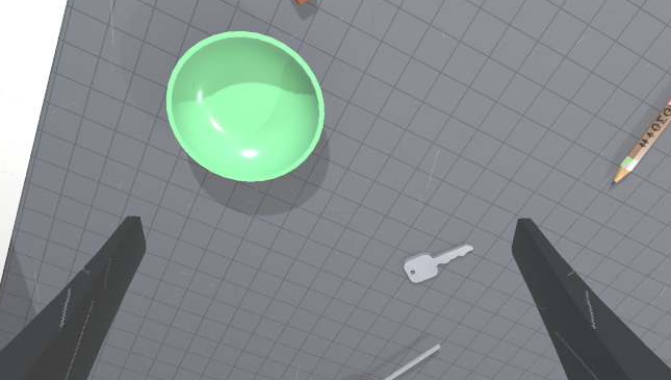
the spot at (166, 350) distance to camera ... 17 inches
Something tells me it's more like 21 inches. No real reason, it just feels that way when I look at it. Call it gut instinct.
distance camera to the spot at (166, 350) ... 17 inches
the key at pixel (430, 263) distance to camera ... 16 inches
